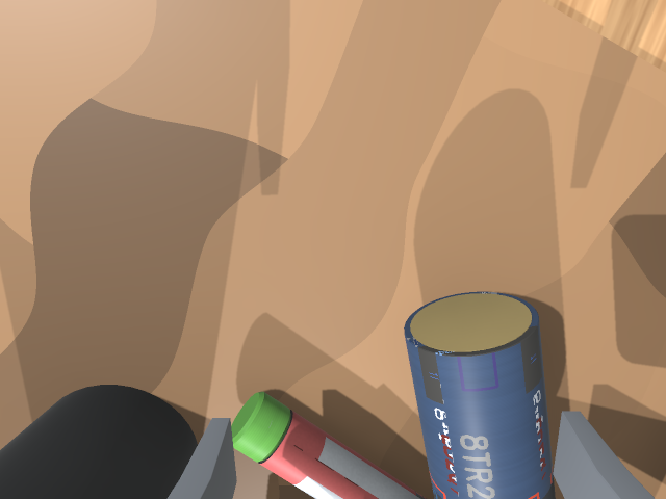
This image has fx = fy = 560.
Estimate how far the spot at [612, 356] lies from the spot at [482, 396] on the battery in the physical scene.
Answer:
5.8 centimeters
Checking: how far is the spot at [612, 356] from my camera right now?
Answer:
It's about 15.8 centimeters away.
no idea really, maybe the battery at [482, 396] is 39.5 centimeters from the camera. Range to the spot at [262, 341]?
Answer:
15.8 centimeters or so.
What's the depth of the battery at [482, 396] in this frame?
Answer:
It's about 12.5 centimeters away.
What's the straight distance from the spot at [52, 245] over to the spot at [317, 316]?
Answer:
Around 7.2 centimeters.
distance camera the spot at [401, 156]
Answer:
It's about 14 centimeters away.
